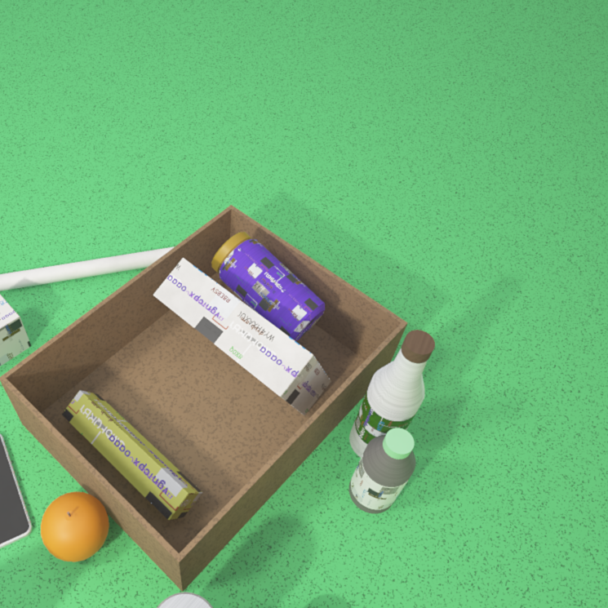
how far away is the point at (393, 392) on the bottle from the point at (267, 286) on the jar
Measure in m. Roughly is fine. 0.21 metres
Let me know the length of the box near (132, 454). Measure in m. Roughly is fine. 0.2 metres
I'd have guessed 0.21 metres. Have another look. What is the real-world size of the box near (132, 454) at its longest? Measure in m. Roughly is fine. 0.2 metres
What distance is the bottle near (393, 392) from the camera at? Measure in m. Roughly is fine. 0.7 metres
